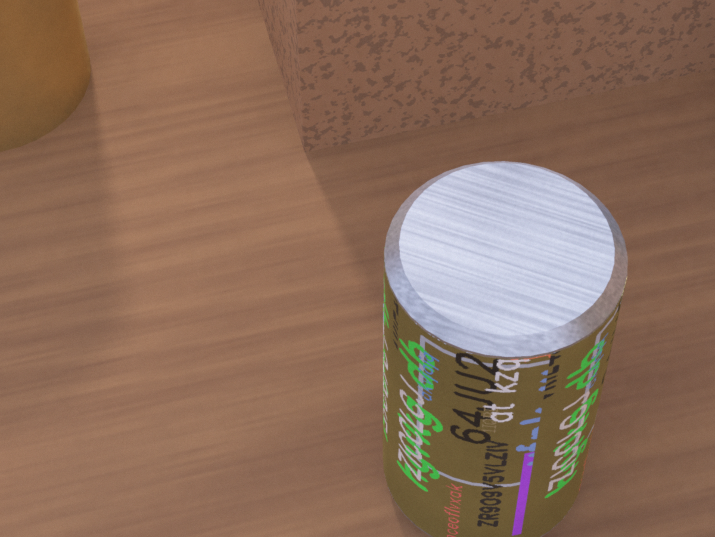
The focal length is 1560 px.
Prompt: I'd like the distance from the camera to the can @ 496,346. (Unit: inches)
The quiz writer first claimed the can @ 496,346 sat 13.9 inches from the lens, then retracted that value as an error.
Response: 15.9

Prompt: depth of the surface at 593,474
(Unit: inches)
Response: 20.3

